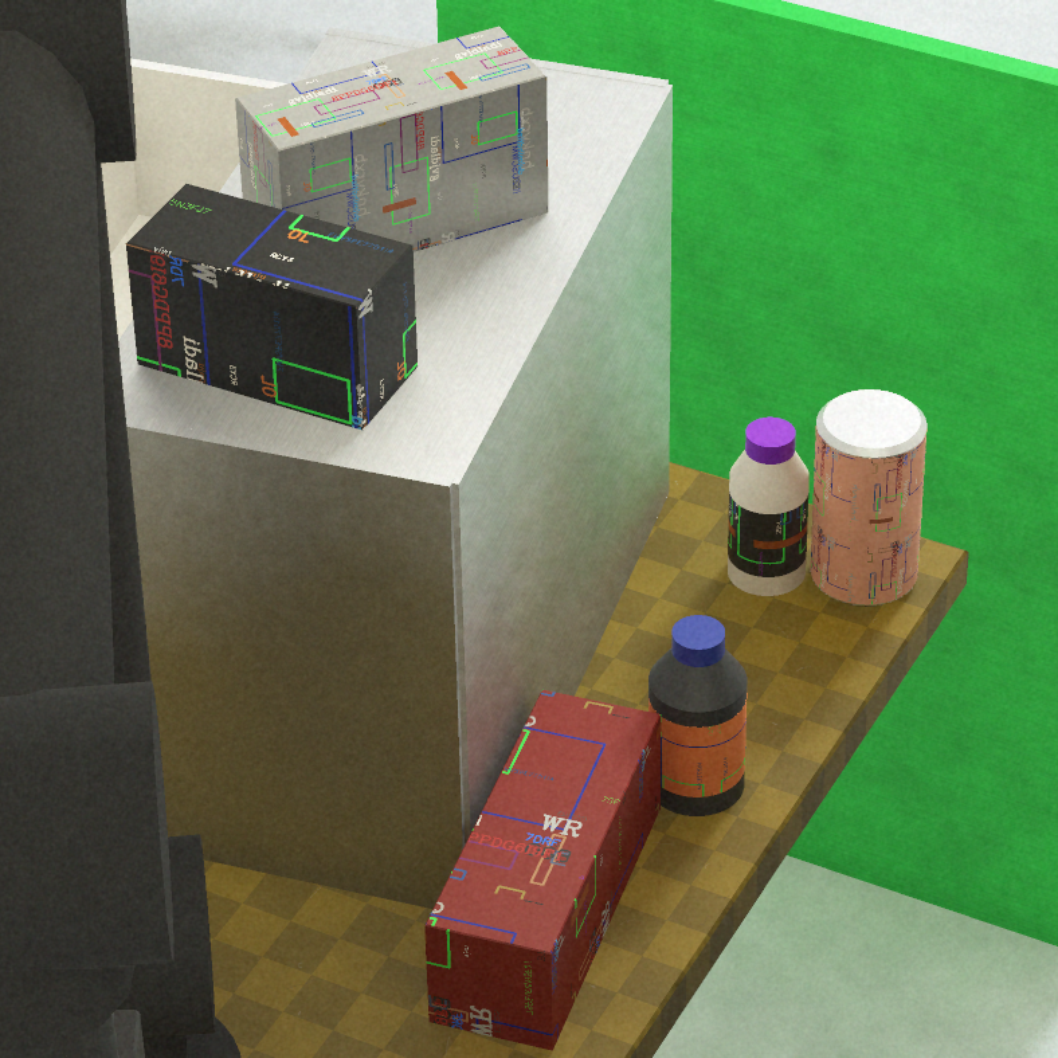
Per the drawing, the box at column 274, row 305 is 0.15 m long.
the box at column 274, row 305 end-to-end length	0.15 m.
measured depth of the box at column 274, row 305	1.91 m.
